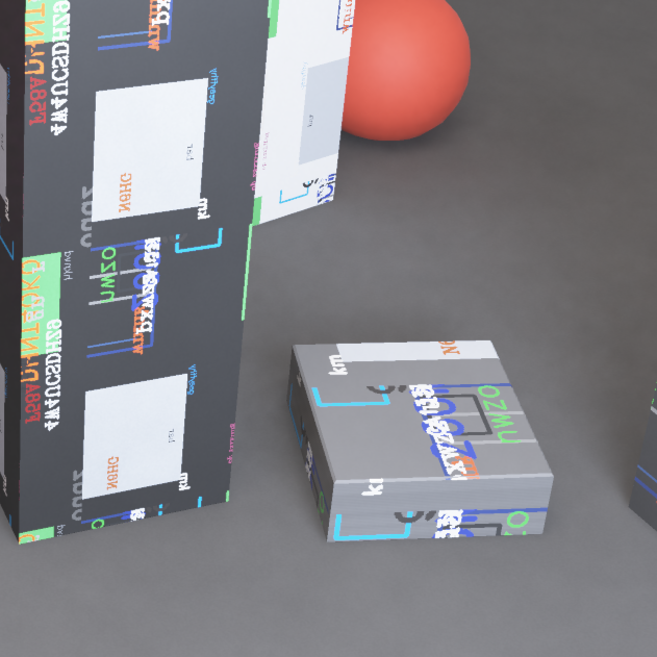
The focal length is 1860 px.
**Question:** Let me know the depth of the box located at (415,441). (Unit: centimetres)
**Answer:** 60.5

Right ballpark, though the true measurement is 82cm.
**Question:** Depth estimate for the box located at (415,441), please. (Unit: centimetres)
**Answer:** 82

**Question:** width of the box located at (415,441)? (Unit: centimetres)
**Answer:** 10.6

